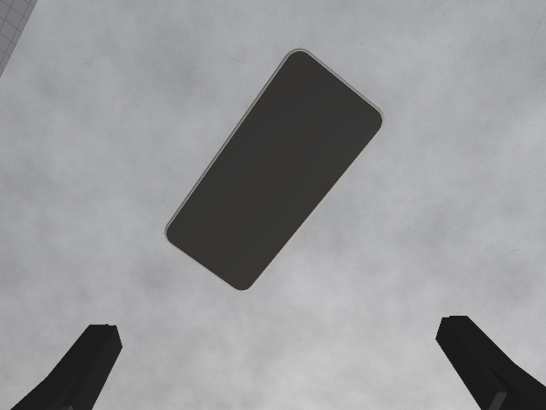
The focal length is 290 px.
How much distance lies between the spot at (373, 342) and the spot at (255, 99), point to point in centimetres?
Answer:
19.3
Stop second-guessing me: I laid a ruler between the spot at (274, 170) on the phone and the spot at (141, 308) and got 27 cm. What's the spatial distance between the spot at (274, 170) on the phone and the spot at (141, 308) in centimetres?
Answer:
27
